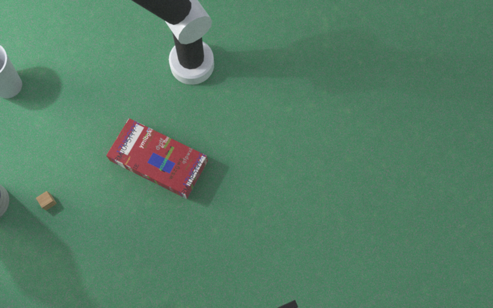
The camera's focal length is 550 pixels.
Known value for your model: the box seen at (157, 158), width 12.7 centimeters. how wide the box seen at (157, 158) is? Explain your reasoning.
Physical size = 12.7 cm (your figure)
Answer: 12.7 cm
